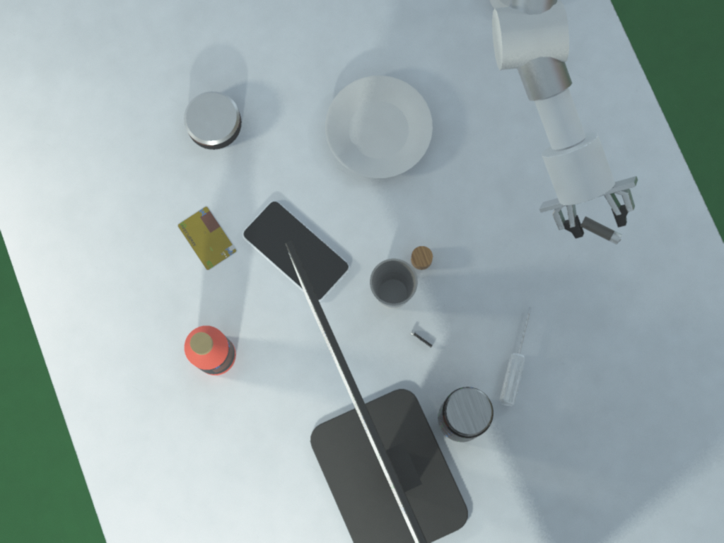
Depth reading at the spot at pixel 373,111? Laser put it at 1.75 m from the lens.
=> 1.75 m
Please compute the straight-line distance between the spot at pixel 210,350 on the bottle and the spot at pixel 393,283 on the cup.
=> around 0.31 m
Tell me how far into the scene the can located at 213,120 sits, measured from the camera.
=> around 1.72 m
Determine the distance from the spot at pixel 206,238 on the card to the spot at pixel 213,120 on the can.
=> around 0.18 m
